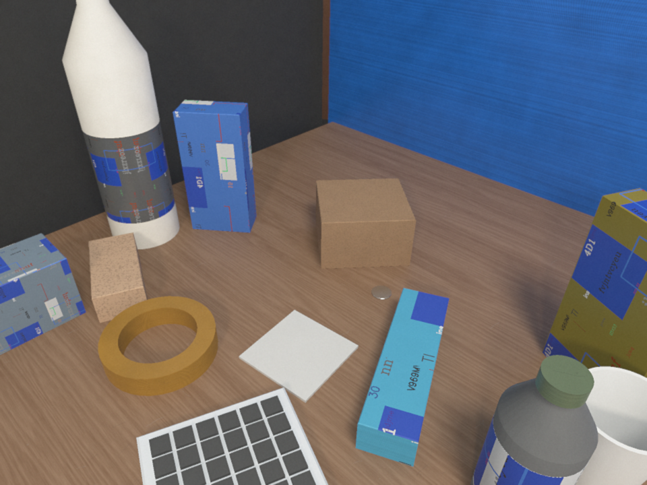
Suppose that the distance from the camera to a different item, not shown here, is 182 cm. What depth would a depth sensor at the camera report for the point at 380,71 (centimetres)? 87.9
